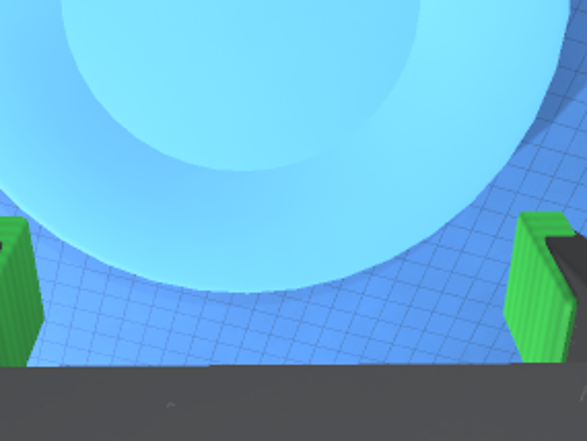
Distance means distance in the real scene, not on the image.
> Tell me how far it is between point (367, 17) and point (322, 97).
about 3.4cm
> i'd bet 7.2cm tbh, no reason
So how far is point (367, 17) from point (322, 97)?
about 3.4cm
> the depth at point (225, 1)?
about 27.5cm
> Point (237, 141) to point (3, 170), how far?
about 8.8cm
